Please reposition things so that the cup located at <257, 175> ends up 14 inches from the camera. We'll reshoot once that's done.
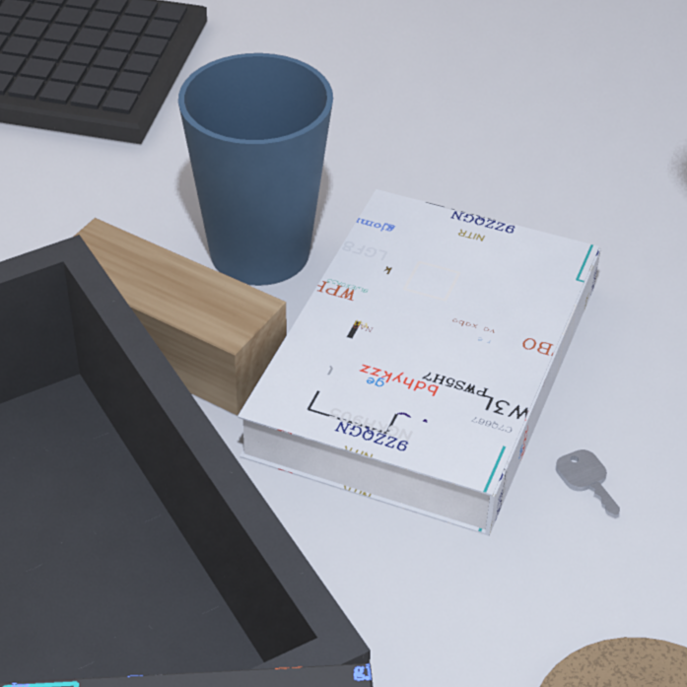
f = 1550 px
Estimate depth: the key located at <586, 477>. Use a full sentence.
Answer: Seen from the camera, the key located at <586, 477> lies at a depth of 28 inches.
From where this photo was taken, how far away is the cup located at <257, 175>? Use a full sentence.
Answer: The cup located at <257, 175> is at a depth of 29 inches.
